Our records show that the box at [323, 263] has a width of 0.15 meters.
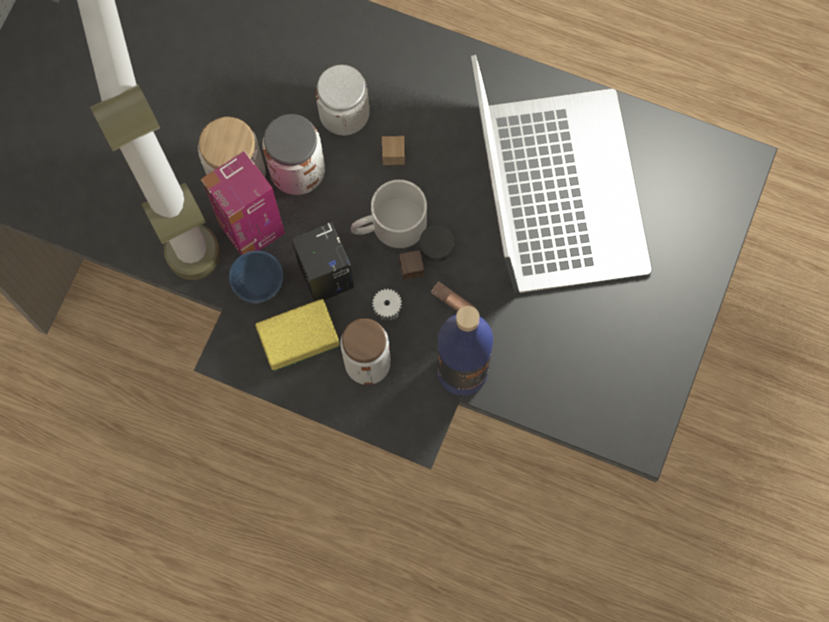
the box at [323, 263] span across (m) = 0.15
